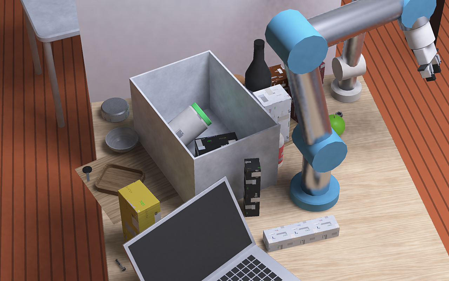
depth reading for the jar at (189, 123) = 2.36 m
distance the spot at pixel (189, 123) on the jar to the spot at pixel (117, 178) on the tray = 0.26 m
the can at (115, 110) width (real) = 0.08 m
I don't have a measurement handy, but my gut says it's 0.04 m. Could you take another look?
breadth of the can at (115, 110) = 0.08 m
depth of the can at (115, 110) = 2.55 m
